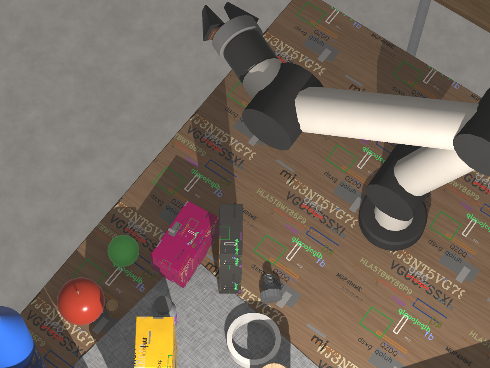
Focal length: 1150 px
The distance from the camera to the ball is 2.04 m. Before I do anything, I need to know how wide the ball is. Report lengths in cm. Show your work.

Distance from the camera = 204.0 cm (your figure)
Endpoints: (108, 250), (139, 250)
Size in the image = 139 - 108 = 31 px
Real size = distance from the camera * size in the image / focal length = 204.0 * 31 / 1150 = 5.5 cm
